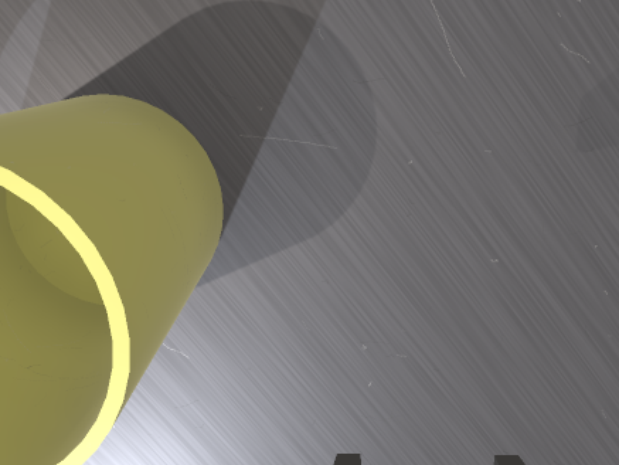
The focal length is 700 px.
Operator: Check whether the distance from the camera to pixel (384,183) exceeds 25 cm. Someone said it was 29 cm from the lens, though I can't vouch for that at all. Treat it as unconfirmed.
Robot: No
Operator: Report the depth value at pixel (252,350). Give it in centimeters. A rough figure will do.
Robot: 23
